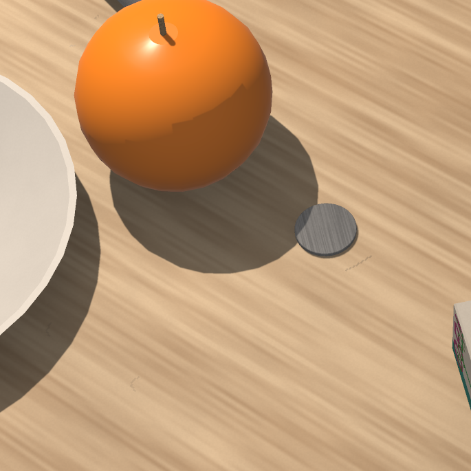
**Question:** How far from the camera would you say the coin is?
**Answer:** It's roughly 73.3 cm from the lens.

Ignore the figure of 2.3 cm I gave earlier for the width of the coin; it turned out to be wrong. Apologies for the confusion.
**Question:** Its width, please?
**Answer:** The coin: about 2.5 cm.

